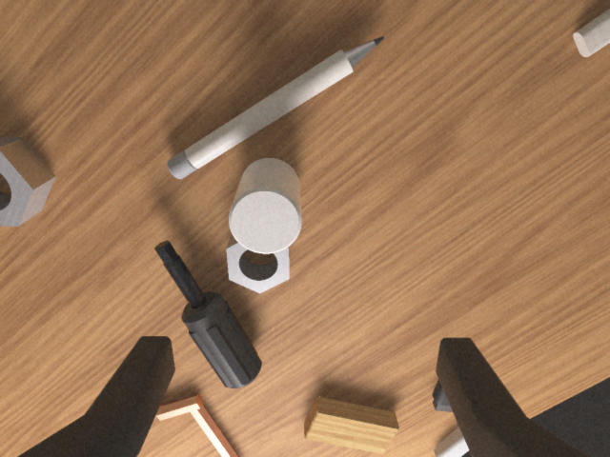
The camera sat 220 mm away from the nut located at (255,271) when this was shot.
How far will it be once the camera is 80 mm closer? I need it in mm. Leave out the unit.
140
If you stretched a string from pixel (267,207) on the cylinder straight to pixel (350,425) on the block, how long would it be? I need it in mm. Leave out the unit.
178
